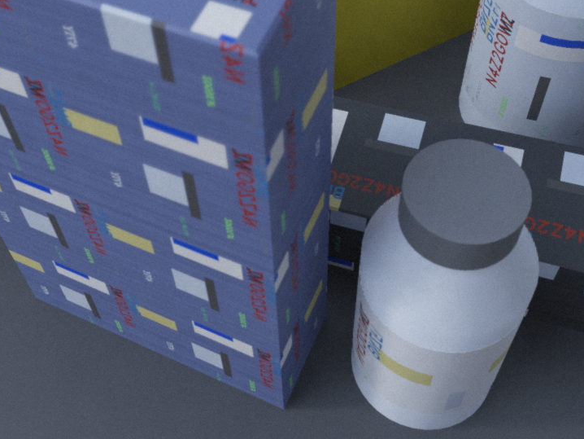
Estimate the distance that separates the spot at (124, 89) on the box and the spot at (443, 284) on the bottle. About 97 mm.
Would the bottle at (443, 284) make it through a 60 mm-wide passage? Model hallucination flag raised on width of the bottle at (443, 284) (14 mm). Yes
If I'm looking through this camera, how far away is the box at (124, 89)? The depth is 180 mm.
